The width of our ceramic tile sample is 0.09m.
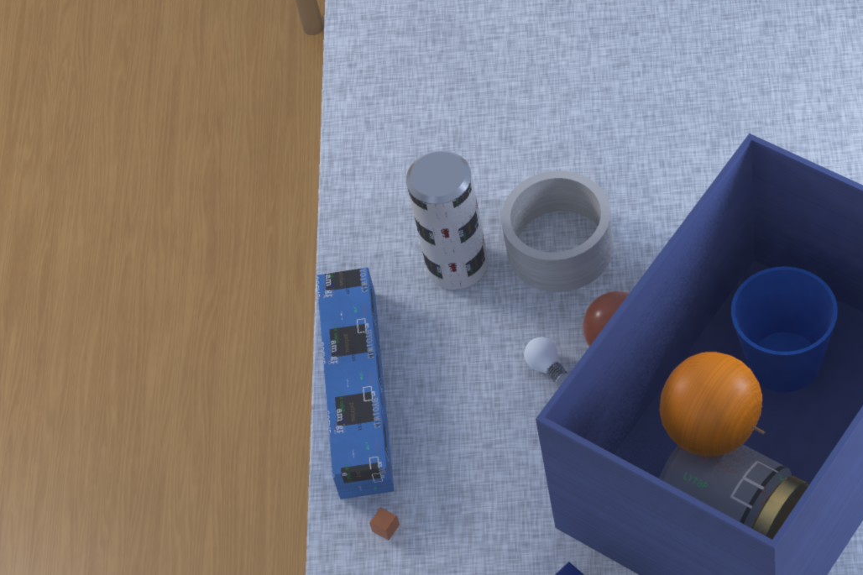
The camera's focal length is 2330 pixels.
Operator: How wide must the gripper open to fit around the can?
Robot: Approx. 0.05m
